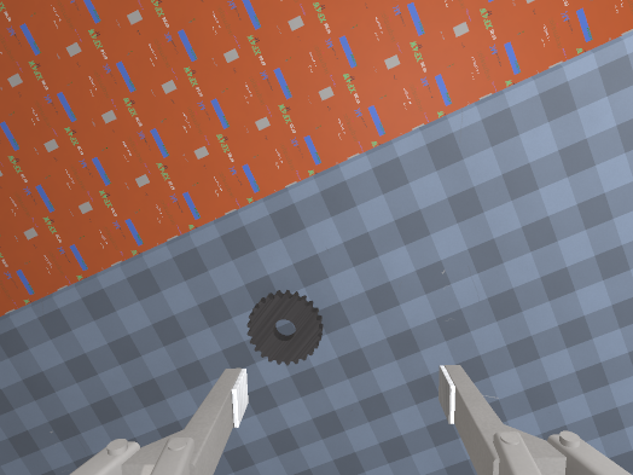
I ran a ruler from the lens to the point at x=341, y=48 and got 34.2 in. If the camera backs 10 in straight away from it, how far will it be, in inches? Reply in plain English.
That comes to 44.2 in.
